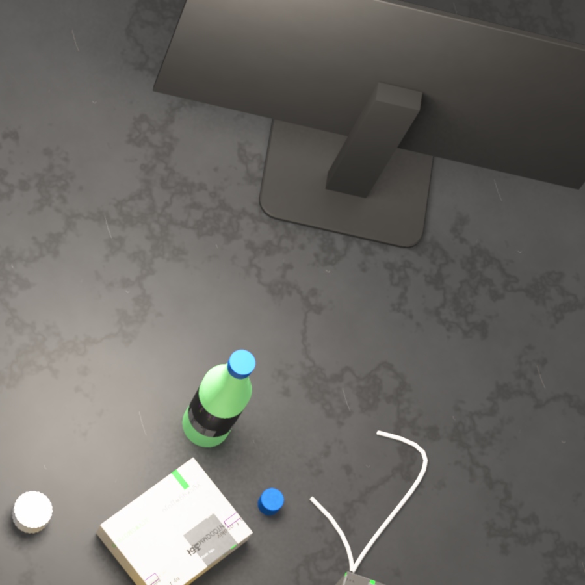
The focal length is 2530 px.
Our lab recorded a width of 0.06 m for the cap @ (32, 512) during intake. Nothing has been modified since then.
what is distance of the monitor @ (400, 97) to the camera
4.14 m
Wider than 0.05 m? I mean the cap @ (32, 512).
Yes
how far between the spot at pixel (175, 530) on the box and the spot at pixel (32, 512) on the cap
0.23 m
